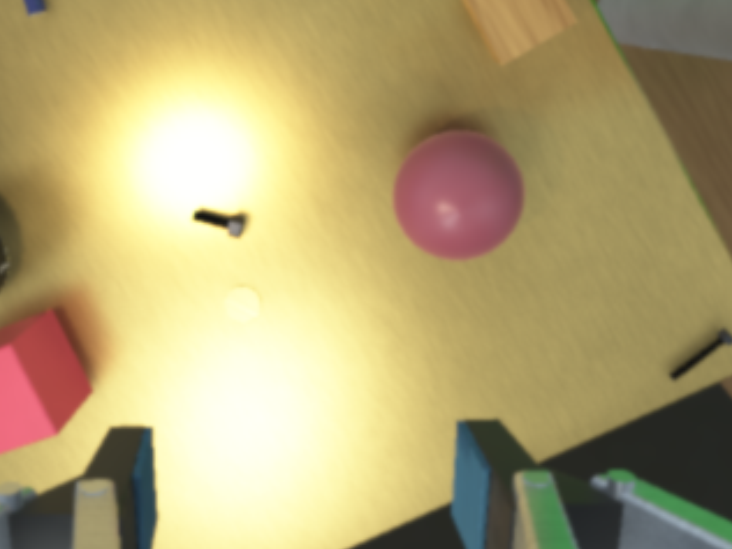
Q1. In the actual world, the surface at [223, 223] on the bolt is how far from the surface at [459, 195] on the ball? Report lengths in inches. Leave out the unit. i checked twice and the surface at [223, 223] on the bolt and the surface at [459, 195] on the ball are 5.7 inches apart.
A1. 5.7

